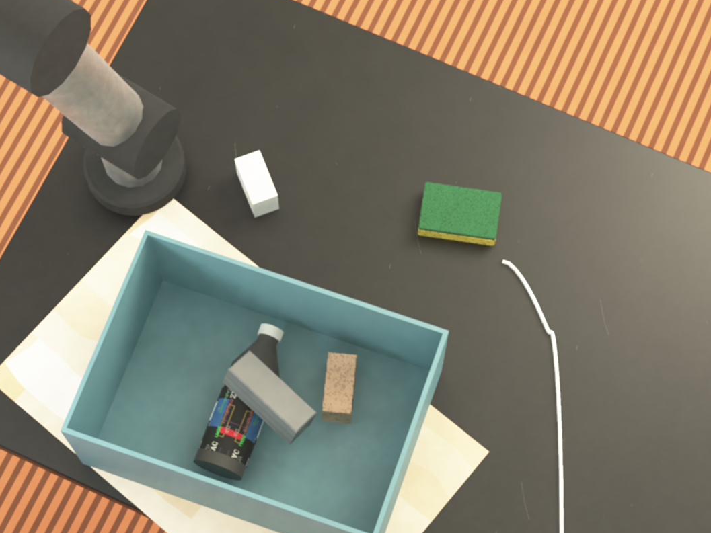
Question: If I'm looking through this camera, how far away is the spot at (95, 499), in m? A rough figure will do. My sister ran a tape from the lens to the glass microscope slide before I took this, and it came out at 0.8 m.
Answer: about 2.9 m

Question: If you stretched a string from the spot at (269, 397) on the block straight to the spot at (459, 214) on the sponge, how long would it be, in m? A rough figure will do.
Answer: about 0.4 m

